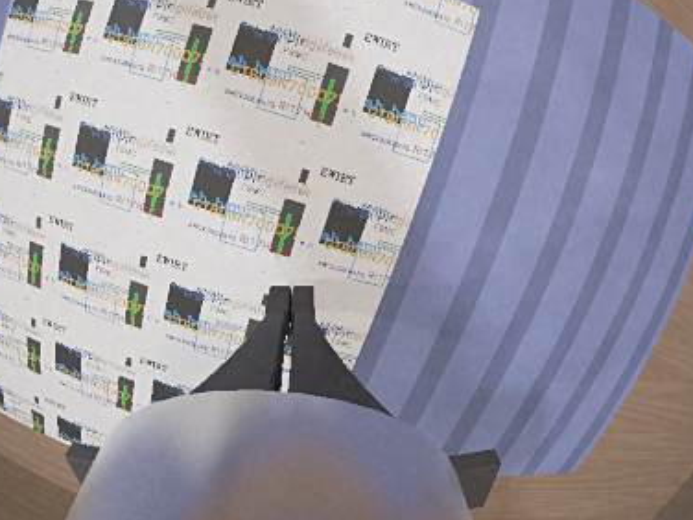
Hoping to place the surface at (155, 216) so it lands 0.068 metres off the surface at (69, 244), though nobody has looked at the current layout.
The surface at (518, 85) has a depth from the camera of 0.164 metres.
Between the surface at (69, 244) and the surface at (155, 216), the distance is 0.049 metres.
